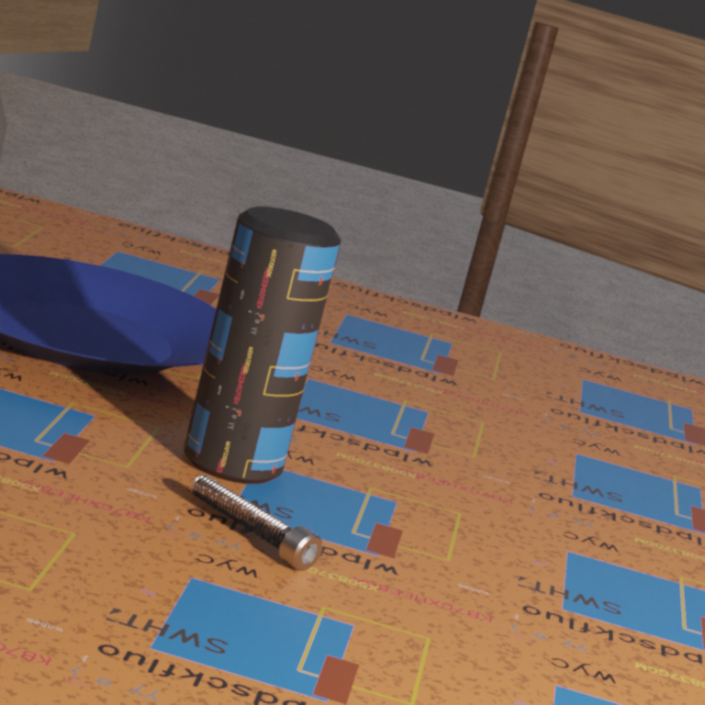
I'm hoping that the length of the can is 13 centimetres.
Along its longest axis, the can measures 13.9 centimetres.
